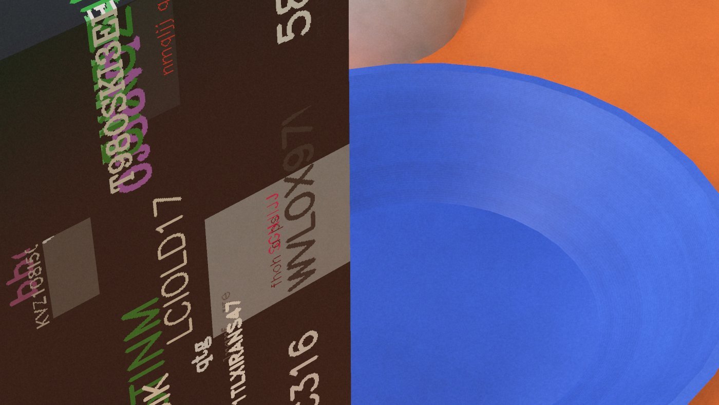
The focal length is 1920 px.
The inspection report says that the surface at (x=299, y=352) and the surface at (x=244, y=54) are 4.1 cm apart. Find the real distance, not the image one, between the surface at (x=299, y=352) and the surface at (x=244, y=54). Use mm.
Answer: Straight line: 41 mm.
